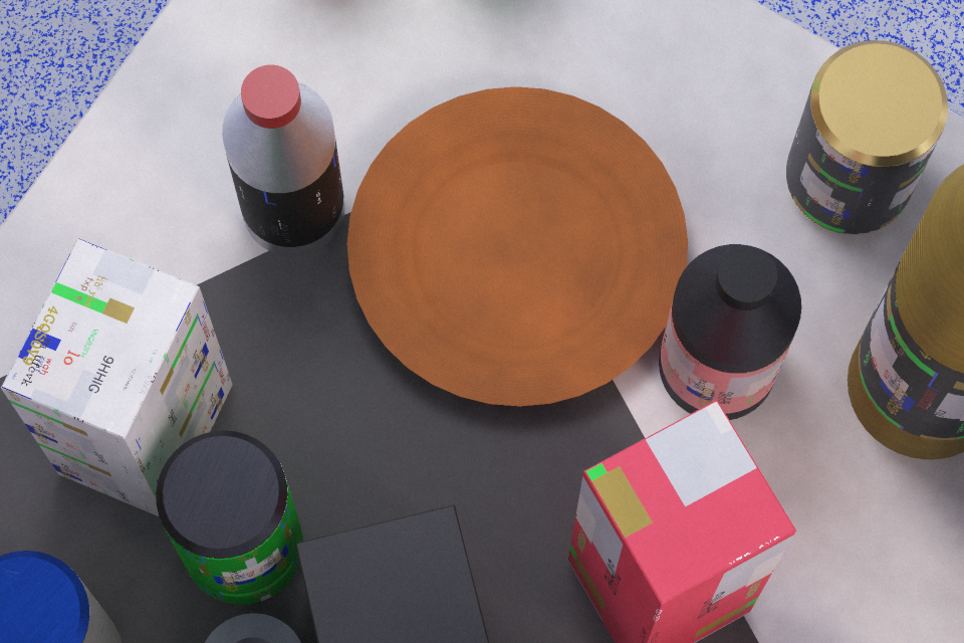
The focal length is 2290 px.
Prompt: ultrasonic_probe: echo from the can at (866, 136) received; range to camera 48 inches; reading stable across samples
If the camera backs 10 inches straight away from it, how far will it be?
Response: 58 inches

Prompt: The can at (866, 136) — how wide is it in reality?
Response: ~2.8 inches

